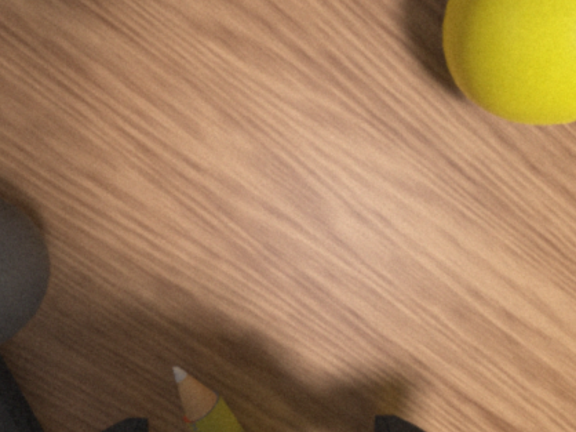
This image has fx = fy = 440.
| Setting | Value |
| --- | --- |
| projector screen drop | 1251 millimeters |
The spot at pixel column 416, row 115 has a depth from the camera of 135 millimeters.
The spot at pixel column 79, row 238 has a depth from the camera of 133 millimeters.
